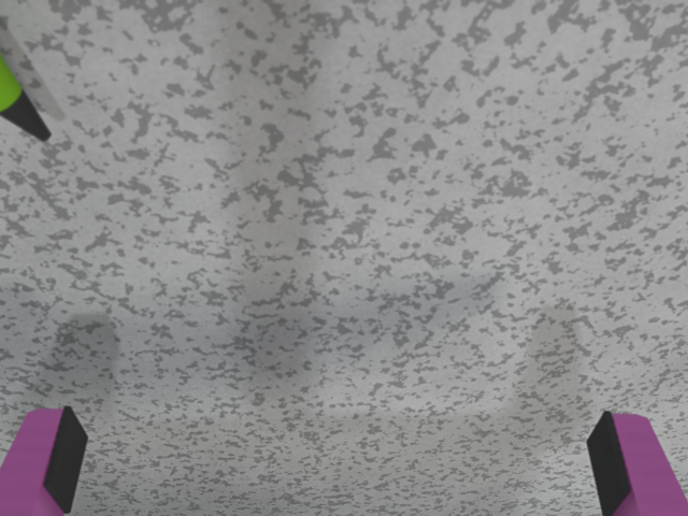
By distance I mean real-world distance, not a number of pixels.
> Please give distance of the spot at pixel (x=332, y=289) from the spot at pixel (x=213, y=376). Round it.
Around 5 cm.
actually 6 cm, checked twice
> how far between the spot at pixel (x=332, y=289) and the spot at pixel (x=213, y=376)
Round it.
Based on your figure, 6 cm.
